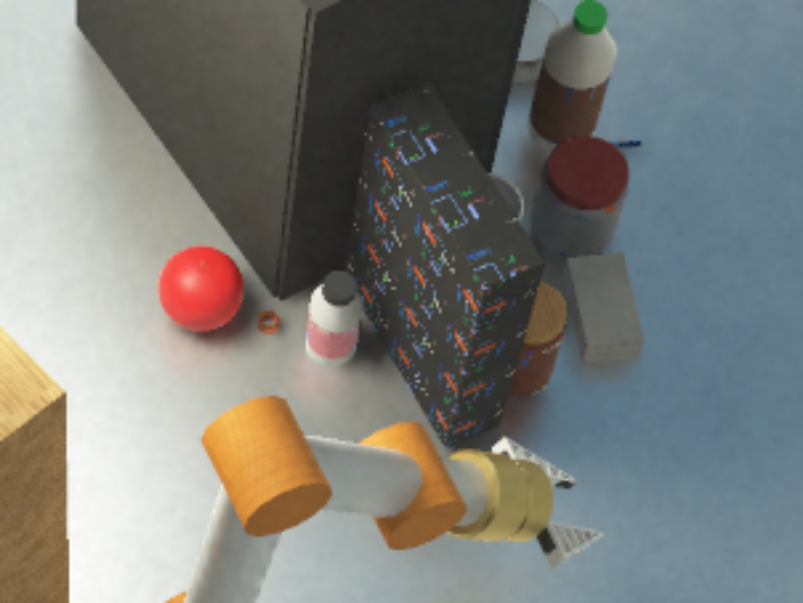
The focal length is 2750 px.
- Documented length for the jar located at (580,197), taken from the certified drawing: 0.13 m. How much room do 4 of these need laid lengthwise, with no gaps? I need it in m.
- 0.52 m
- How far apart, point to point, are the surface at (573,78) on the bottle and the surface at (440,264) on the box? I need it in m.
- about 0.36 m
